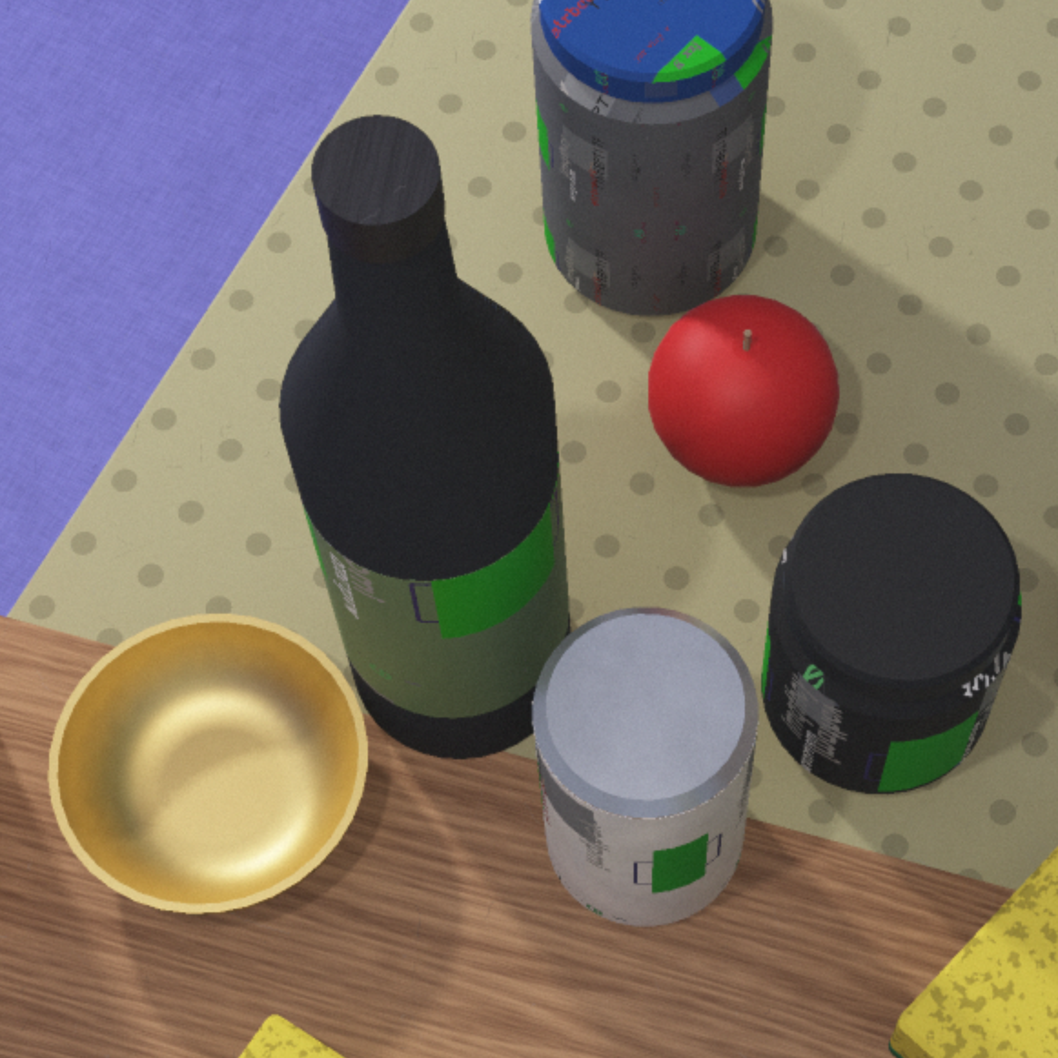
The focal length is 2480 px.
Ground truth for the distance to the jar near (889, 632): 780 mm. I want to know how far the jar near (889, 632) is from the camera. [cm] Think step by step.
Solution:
Depth ~ 78.0 cm (given)
Answer: 78.0 cm
